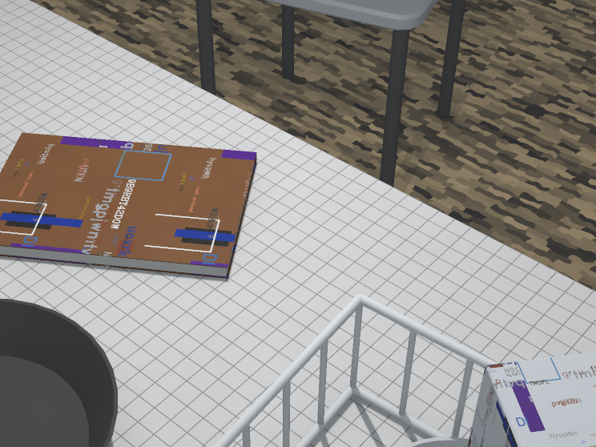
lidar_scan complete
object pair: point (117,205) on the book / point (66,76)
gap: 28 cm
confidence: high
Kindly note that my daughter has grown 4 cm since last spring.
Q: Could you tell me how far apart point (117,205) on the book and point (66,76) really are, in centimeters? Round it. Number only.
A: 28
